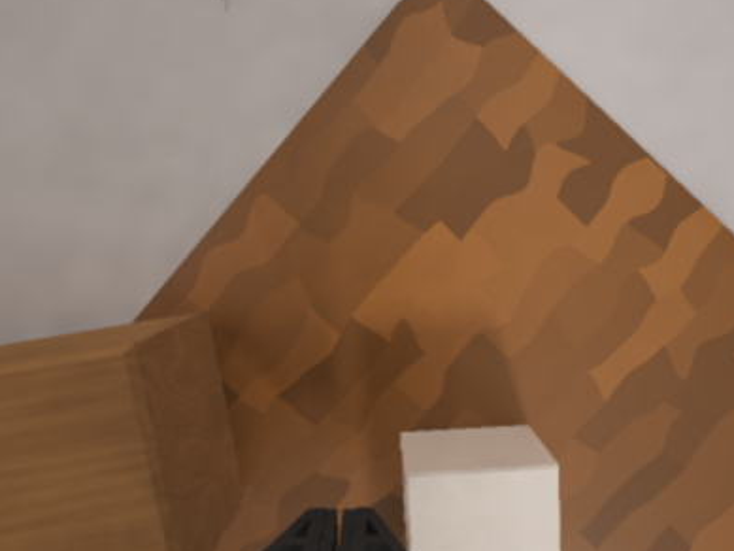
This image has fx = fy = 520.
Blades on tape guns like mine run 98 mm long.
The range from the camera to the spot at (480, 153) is 122 mm.
